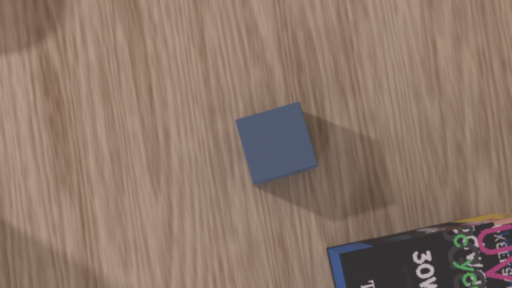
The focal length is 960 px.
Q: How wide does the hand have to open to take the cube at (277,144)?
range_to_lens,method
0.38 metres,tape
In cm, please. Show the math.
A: Depth ~ 38.0 cm (as stated)
Edges: (244, 153), (309, 134)
Apparent size = sqrt((309 - 244)**2 + (153 - 134)**2) = 68 px
Real size = depth * apparent size / focal length = 38.0 * 68 / 960 = 2.7 cm
